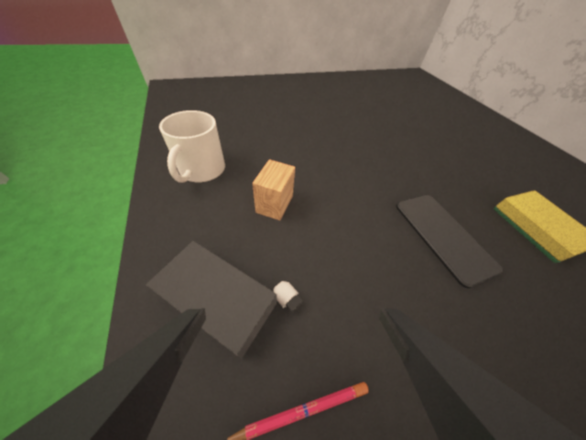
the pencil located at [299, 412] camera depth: 0.194 metres
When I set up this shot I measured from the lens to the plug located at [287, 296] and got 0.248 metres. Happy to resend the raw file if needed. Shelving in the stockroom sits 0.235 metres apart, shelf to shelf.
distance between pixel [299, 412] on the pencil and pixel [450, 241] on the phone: 0.298 metres
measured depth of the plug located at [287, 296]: 0.248 metres
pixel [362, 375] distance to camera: 0.221 metres
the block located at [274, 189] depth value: 0.288 metres
